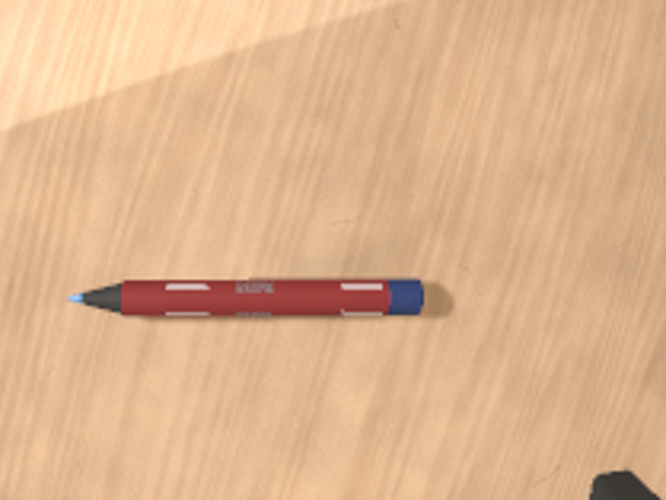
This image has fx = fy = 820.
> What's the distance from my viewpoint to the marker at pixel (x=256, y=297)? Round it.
13 inches
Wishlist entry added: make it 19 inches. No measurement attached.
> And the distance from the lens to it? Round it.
13 inches
